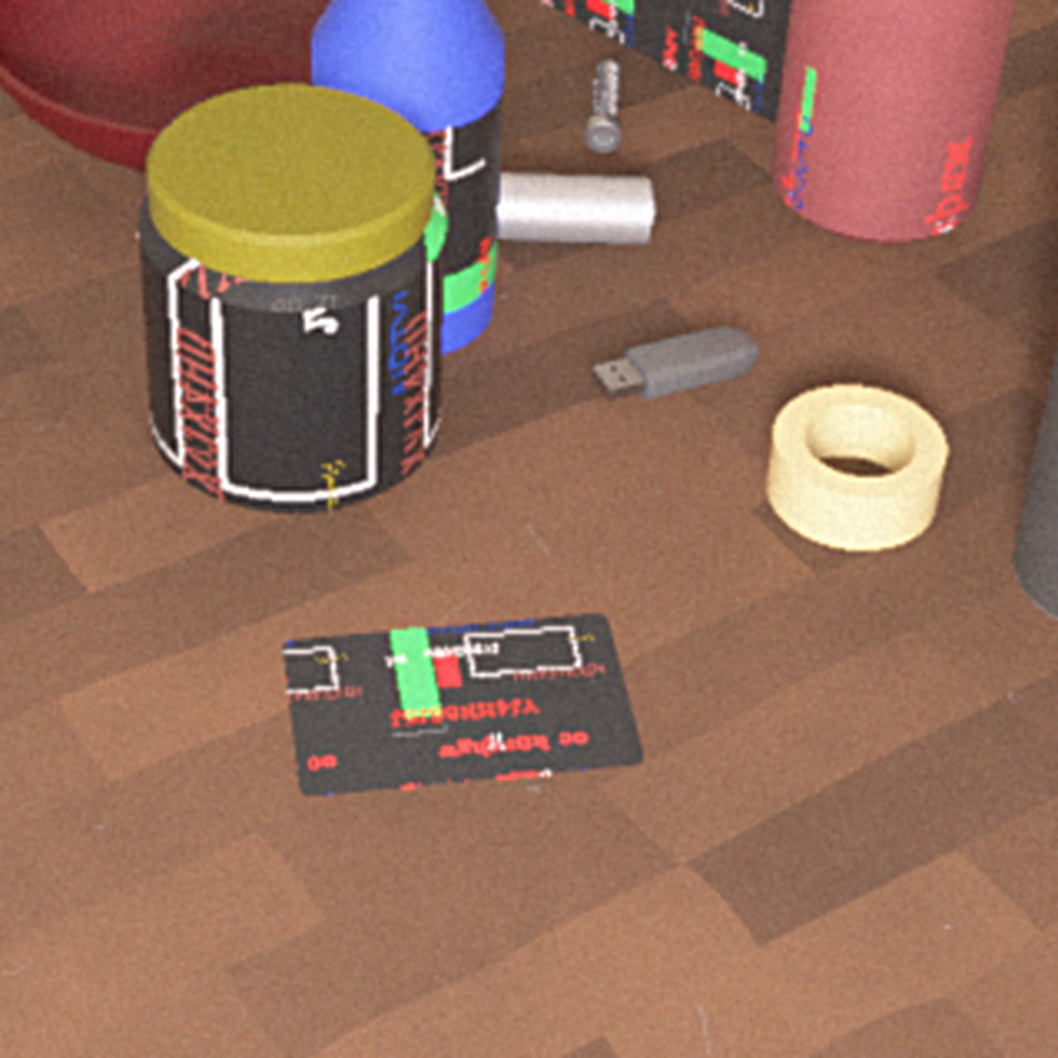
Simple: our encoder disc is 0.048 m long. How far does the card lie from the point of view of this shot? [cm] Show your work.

Actual span ≈ 8.5 cm
Endpoints: (292, 718), (626, 687)
Apparent span = sqrt((626 - 292)^2 + (718 - 687)^2) = 335 px
Focal length ≈ 2510 px
Distance = focal length * actual span / apparent span = 2510 * 8.5 / 335 = 63.7 cm
